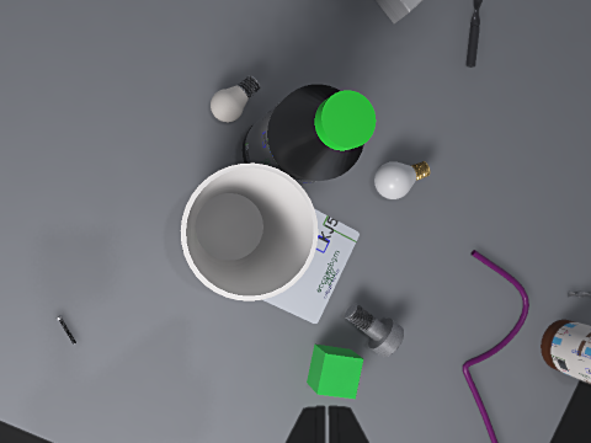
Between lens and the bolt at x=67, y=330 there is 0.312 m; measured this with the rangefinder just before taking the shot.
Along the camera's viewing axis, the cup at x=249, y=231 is 0.334 m out.
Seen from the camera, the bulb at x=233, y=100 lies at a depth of 0.315 m.
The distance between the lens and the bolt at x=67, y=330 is 0.312 m.
